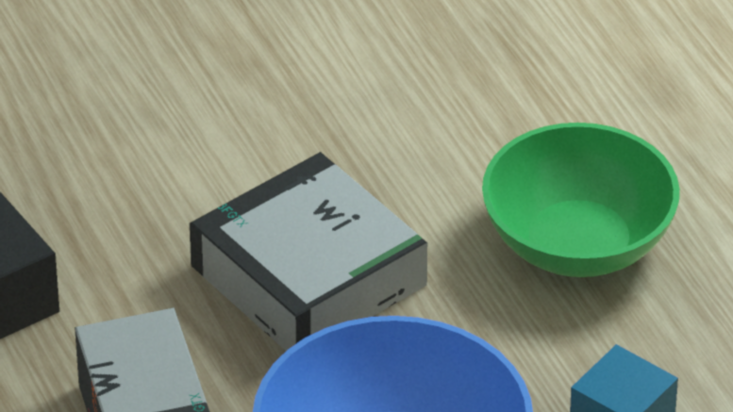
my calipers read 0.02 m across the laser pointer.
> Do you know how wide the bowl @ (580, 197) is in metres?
0.09 m
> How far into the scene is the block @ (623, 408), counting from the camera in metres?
1.81 m
